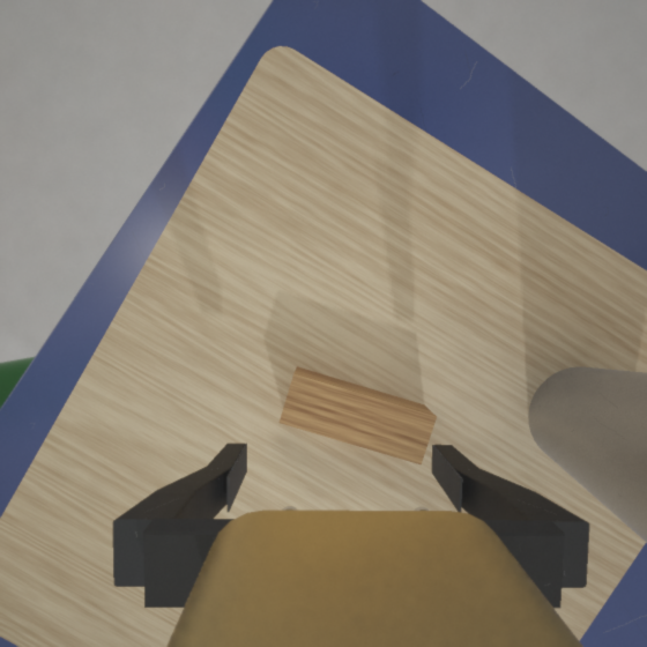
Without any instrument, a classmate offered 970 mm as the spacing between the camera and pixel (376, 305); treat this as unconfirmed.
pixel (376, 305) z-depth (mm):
175
